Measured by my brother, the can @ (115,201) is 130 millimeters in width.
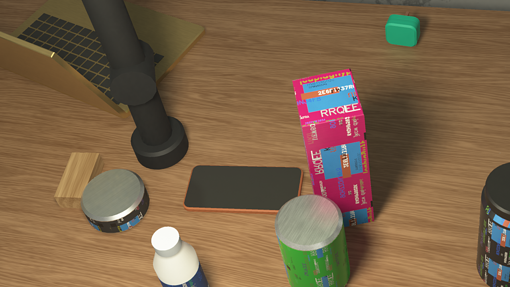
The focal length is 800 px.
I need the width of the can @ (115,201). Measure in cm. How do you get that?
Physical size ≈ 13.0 cm (from the question)
There's nothing to calculate: the width is 13.0 cm.
